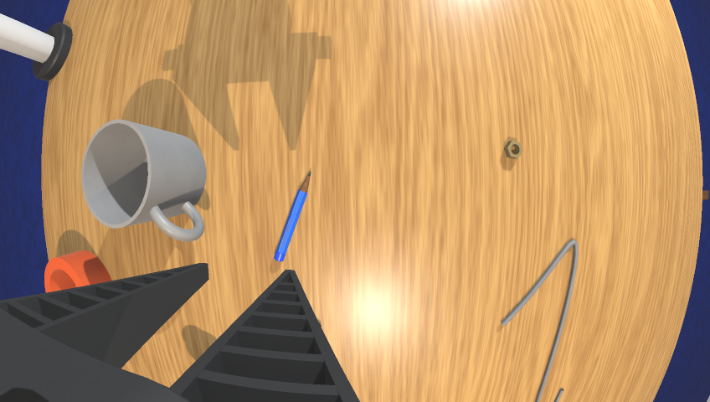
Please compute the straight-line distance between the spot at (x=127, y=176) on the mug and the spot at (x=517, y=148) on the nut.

38.9 centimeters

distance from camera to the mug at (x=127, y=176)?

23.9 centimeters

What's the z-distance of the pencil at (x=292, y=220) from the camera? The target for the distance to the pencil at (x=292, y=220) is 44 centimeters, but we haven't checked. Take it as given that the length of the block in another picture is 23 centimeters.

26.4 centimeters

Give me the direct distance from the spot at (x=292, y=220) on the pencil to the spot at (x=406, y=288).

12.5 centimeters

